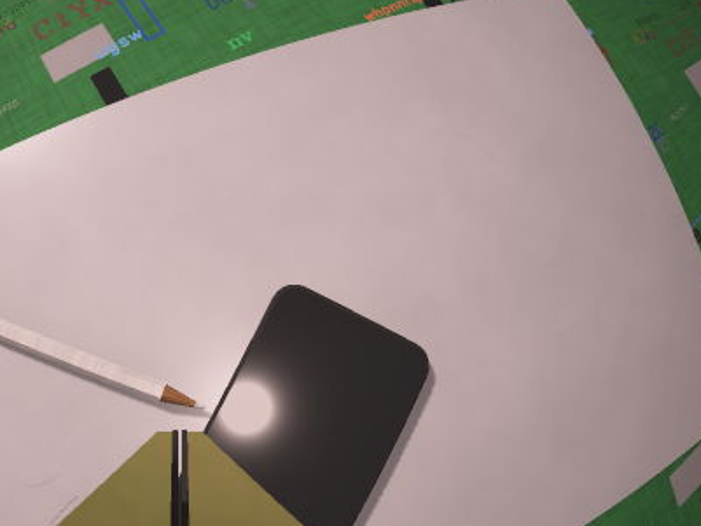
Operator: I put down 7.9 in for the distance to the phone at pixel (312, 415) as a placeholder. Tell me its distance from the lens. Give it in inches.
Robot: 8.9
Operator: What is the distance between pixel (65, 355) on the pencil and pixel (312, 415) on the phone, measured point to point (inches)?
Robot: 4.3
